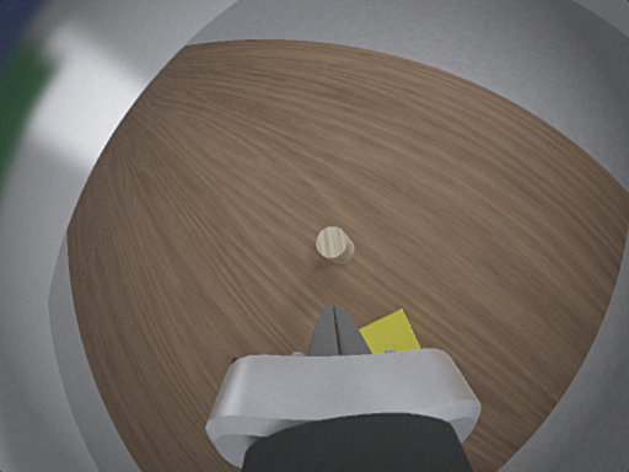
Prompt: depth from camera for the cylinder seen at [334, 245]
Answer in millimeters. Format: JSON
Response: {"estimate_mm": 268}

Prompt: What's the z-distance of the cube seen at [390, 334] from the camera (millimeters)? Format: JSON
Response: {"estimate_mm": 212}

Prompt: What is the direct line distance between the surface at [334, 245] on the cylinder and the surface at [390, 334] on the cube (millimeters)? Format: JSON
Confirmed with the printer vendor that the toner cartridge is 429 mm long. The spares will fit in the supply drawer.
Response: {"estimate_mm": 112}

